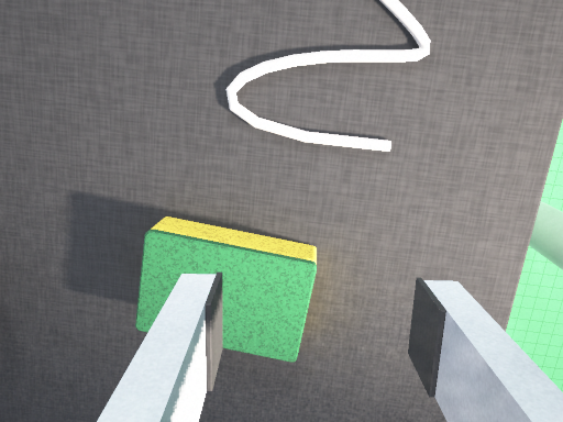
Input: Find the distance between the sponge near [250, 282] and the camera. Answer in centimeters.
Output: 22.7
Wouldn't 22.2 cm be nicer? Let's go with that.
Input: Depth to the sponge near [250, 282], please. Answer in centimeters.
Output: 22.7
